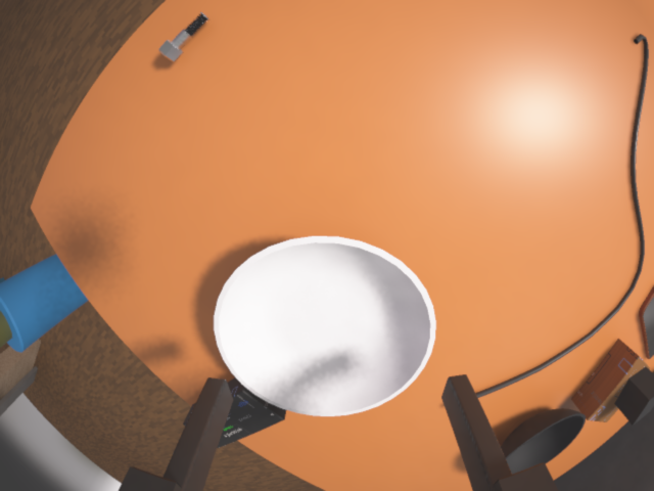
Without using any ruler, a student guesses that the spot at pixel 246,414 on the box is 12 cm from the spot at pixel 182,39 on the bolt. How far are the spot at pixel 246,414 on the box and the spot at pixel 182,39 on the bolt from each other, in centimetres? About 23.7 centimeters
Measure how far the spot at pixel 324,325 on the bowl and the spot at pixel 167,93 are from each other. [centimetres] About 16.7 centimeters
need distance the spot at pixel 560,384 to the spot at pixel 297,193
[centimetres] About 30.5 centimeters
